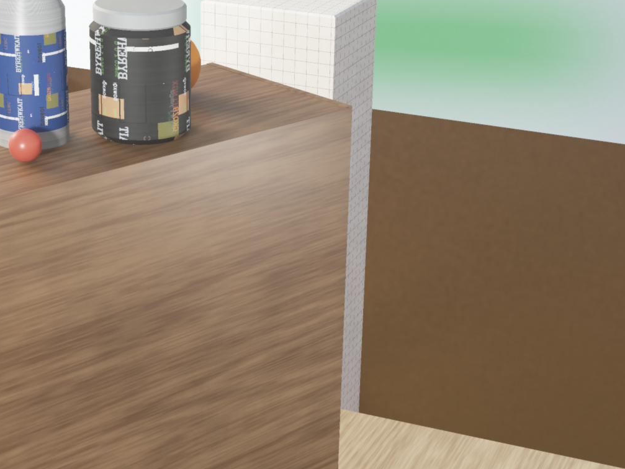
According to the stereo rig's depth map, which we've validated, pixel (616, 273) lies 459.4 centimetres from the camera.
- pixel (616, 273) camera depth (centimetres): 459.4
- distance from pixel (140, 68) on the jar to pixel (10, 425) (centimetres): 30.8
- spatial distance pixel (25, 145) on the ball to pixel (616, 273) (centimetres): 360.8
